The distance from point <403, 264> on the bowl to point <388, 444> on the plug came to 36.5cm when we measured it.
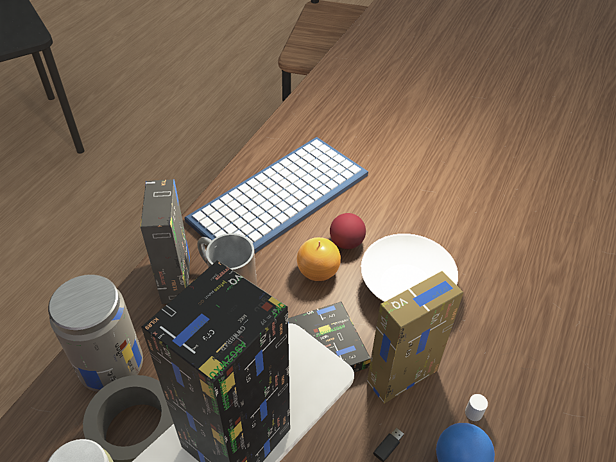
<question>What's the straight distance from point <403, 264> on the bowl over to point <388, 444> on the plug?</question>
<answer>36.5cm</answer>
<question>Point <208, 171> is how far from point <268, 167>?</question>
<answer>146.2cm</answer>
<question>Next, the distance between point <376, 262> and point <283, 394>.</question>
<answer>58.9cm</answer>
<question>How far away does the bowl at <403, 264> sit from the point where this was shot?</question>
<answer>119cm</answer>
